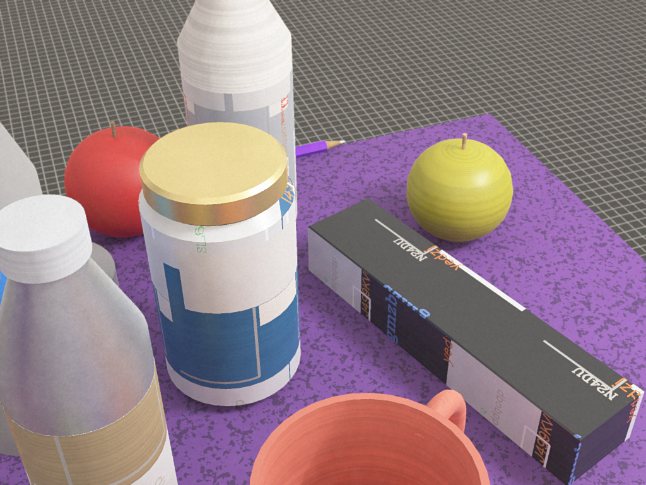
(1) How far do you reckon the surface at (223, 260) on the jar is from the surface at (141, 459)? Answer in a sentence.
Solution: My estimate is 3.7 inches.
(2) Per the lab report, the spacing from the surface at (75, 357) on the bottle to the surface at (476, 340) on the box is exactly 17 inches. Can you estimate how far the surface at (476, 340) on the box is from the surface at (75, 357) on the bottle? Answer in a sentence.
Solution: I get 17 inches.
